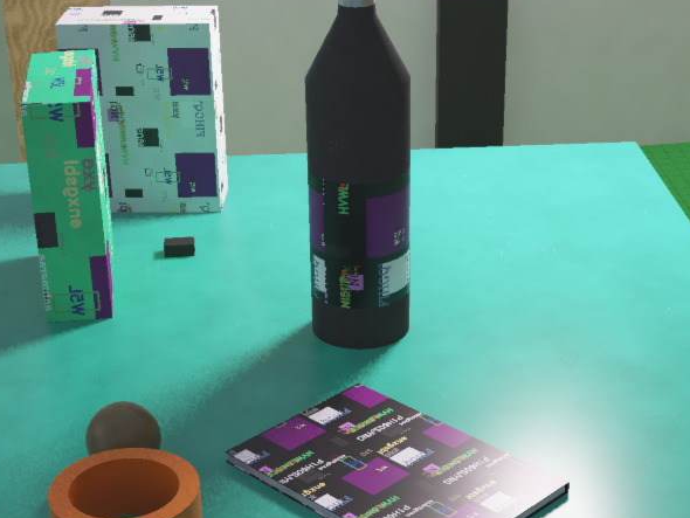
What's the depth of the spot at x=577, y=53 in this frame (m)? Its depth is about 4.046 m.
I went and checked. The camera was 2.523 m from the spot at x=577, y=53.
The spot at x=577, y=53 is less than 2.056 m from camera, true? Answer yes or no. No
